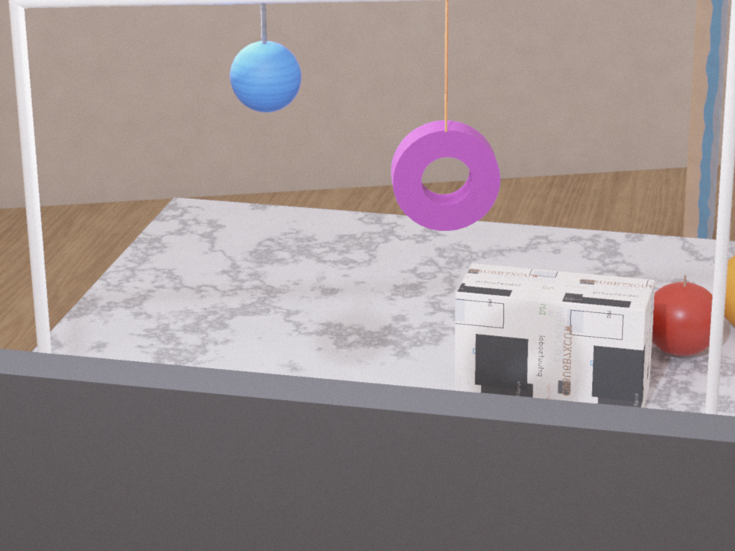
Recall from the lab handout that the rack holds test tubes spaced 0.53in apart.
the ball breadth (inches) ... 1.6
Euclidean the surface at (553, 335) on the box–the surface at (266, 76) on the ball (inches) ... 20.3
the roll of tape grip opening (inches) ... 2.6
